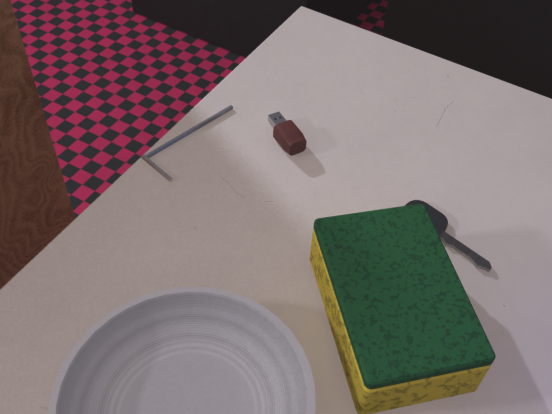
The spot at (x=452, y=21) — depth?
0.734 meters
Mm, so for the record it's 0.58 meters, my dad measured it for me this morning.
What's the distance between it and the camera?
0.58 meters
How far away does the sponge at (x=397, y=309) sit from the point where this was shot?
0.237 meters
